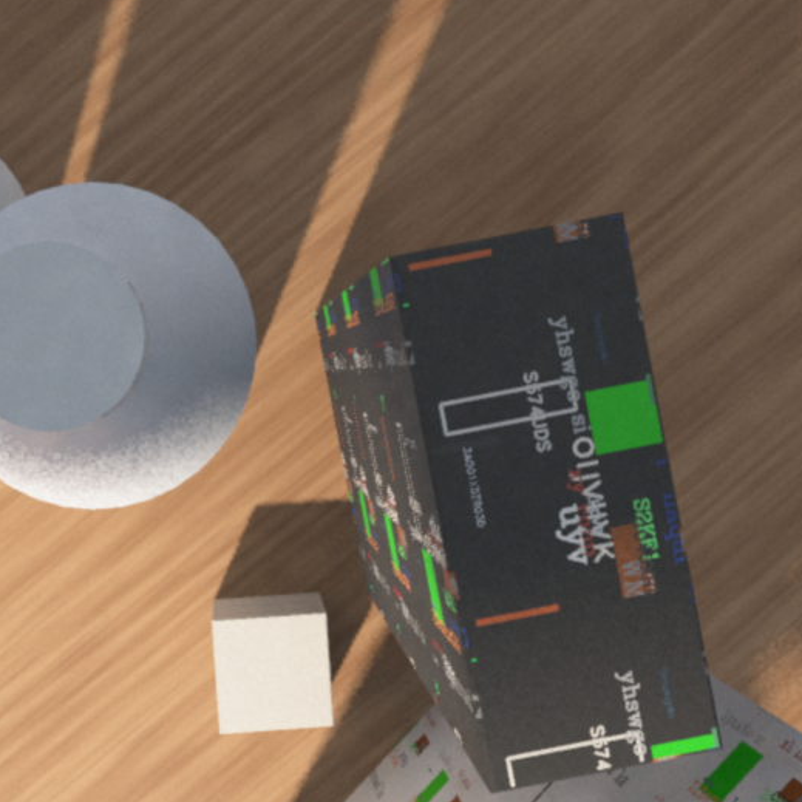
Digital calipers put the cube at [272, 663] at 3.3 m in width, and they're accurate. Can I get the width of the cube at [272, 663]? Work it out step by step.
3.3 m can't be right, so I'll go by the picture.
Depth ~ 36.2 cm
Endpoints: (215, 666), (327, 658)
Apparent size = sqrt((327 - 215)**2 + (666 - 658)**2) = 112 px
Focal length ~ 1230 px
Physical size = depth * apparent size / focal length = 36.2 * 112 / 1230 = 3.3 cm
